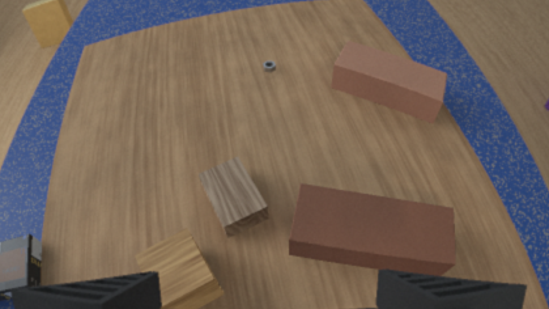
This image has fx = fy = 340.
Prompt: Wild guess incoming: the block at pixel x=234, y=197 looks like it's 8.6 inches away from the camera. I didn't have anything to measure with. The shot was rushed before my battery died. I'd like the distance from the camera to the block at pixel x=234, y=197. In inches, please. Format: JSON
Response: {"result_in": 10.1}

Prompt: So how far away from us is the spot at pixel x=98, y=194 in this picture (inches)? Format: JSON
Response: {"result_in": 11.3}

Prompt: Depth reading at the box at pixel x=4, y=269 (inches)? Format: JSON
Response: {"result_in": 8.6}

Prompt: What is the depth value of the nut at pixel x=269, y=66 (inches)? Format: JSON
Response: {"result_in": 15}

